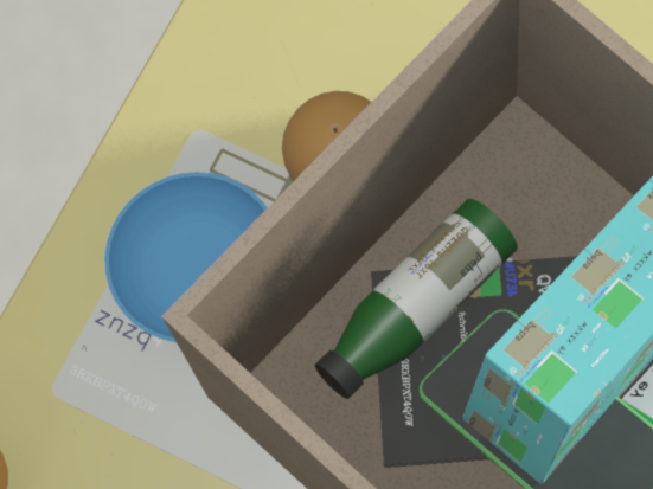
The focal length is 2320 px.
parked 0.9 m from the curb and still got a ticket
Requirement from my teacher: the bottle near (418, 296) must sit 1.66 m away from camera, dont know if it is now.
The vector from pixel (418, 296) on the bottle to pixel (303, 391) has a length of 0.13 m.
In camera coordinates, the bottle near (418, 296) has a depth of 1.43 m.
